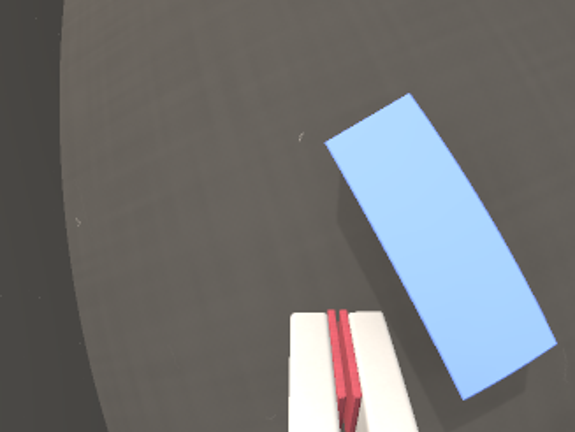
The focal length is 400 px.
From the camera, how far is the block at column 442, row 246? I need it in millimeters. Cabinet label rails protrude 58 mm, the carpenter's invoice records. 78 mm.
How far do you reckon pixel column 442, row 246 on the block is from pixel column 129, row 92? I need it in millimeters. 122 mm.
